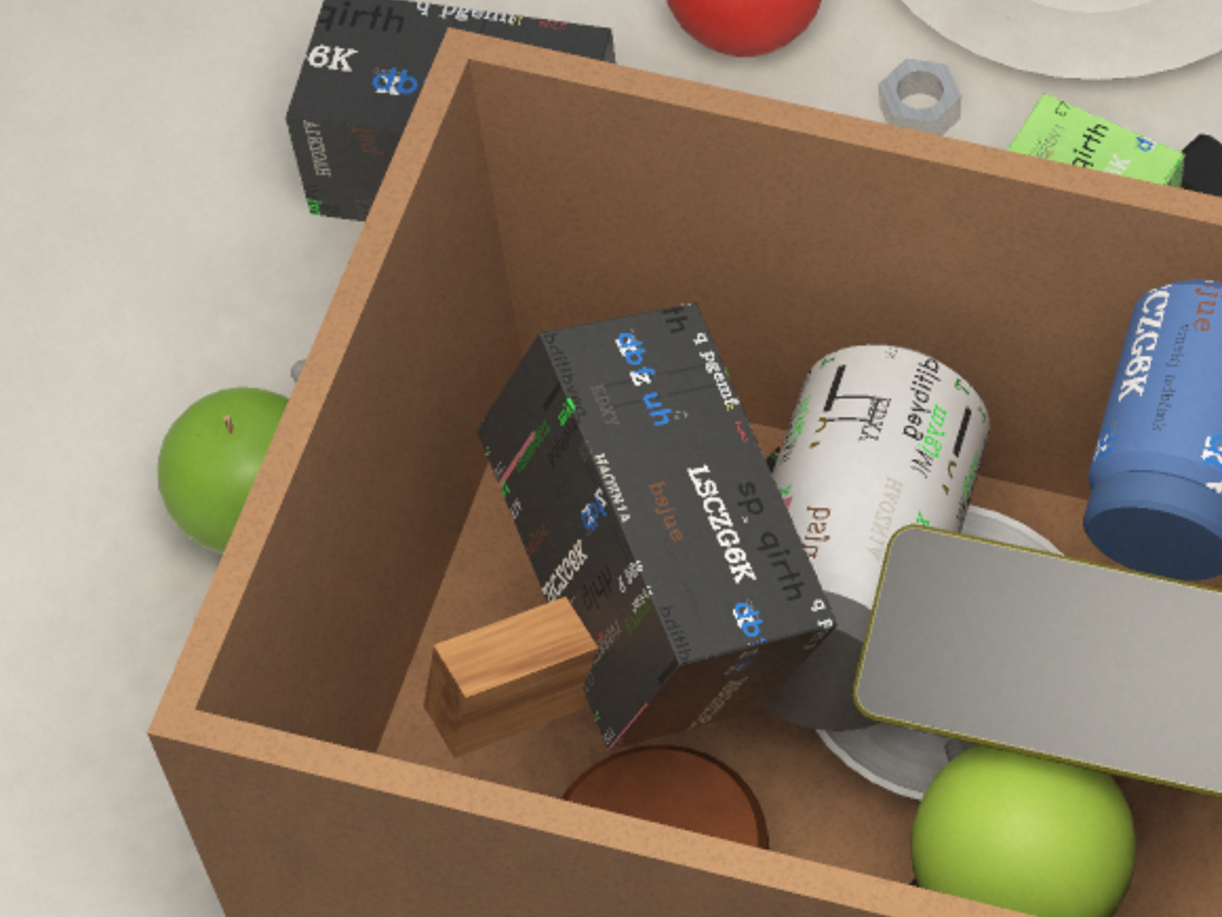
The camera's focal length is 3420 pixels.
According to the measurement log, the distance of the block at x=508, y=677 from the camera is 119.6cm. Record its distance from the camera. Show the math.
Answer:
Depth ≈ 119.6 cm (as stated)
No estimate is needed, so the answer is 119.6 cm.
